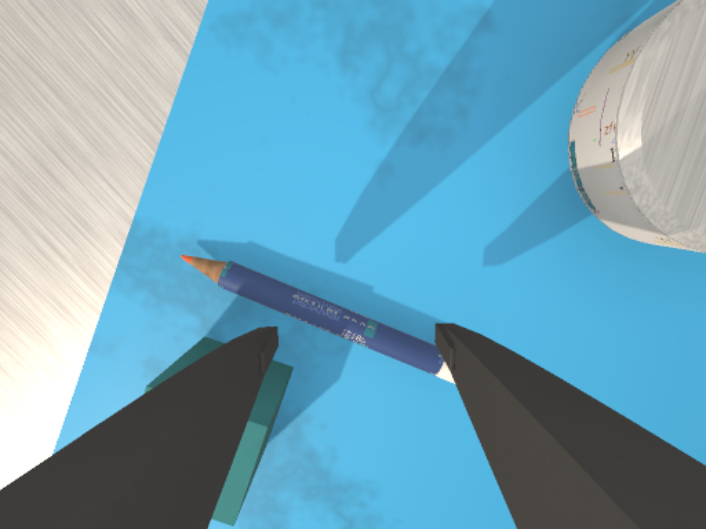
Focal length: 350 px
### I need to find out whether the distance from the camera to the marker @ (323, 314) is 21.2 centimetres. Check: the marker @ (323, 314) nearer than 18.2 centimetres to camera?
yes

